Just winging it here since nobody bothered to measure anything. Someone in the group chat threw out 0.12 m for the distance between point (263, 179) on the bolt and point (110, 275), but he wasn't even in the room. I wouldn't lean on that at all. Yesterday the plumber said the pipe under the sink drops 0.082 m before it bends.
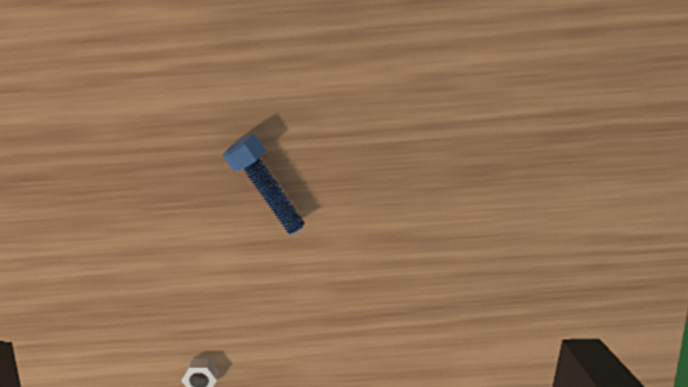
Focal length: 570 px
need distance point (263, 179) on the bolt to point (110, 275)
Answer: 0.097 m
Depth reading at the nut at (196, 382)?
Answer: 0.302 m
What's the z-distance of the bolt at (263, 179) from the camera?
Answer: 0.258 m
